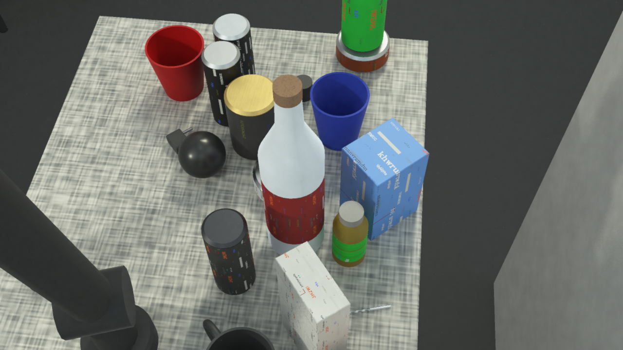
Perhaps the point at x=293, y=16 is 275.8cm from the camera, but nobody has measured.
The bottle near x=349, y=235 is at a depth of 85.4cm.
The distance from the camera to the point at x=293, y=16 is 243.4cm.
